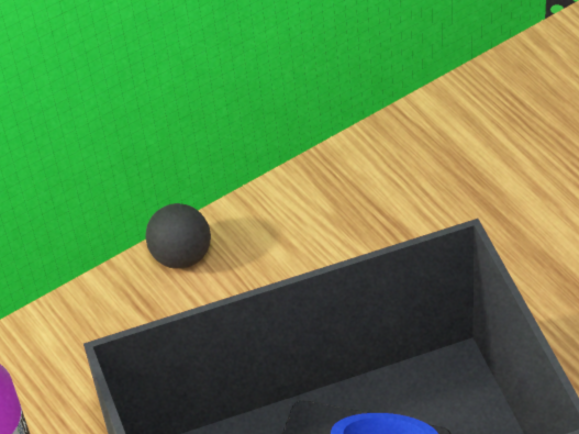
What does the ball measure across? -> Just about 0.07m.
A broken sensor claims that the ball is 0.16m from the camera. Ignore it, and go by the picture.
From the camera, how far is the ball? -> It's roughly 1.83m from the lens.
